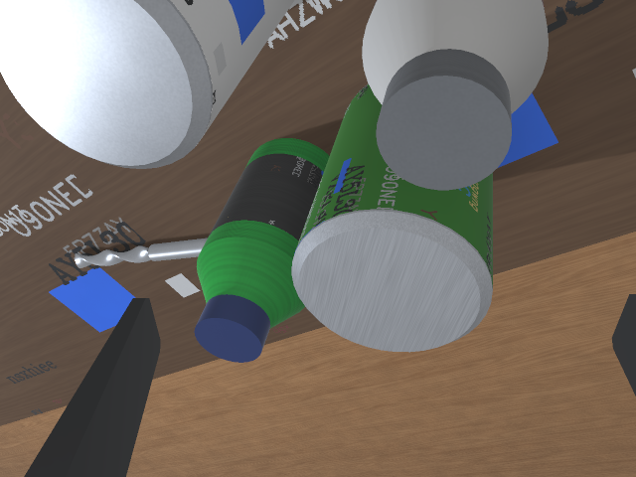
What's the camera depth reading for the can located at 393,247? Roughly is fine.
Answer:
approx. 0.19 m
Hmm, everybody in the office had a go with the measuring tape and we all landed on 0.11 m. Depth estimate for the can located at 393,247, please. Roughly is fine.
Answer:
0.11 m
